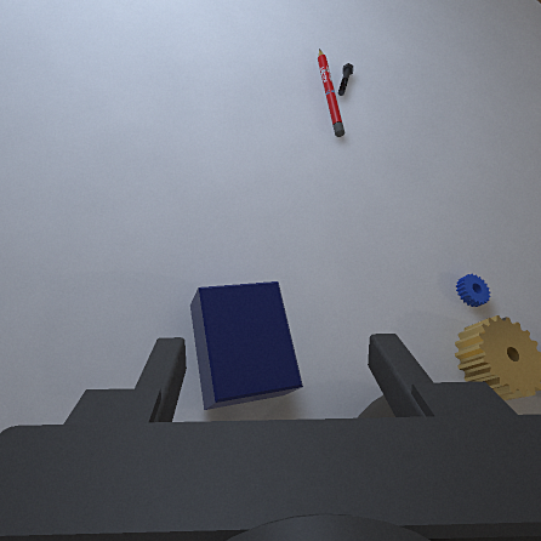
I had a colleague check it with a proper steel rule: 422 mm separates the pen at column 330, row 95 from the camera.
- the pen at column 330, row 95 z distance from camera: 422 mm
